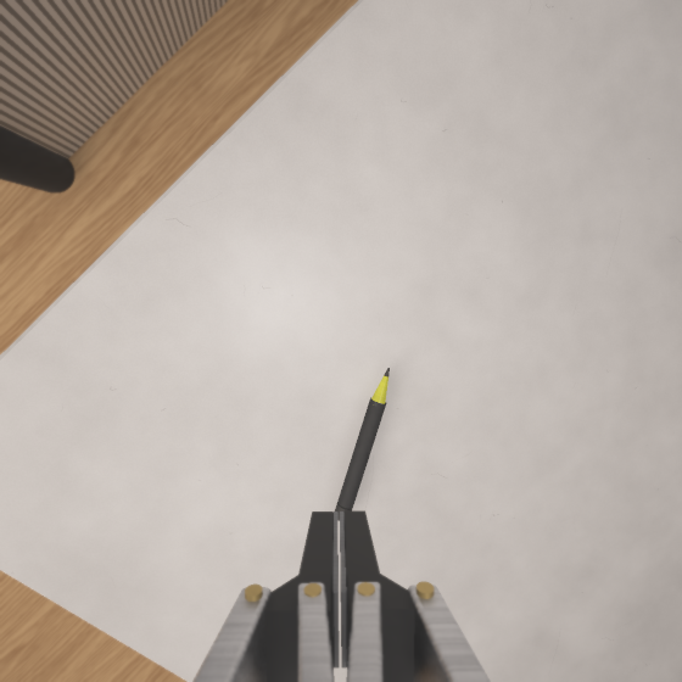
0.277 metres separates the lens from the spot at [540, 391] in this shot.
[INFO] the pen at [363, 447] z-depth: 0.25 metres.
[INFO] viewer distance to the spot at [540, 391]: 0.277 metres.
